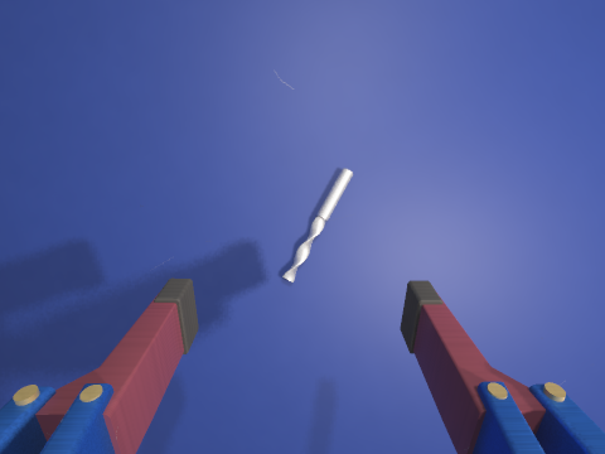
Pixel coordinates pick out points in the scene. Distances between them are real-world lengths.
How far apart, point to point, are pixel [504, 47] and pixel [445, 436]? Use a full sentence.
The distance from pixel [504, 47] to pixel [445, 436] is 31.4 cm.
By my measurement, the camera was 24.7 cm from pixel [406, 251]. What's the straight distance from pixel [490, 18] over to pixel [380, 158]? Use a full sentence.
The straight-line distance between pixel [490, 18] and pixel [380, 158] is 14.8 cm.
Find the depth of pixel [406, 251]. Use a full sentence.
The range from the camera to pixel [406, 251] is 24.7 cm.
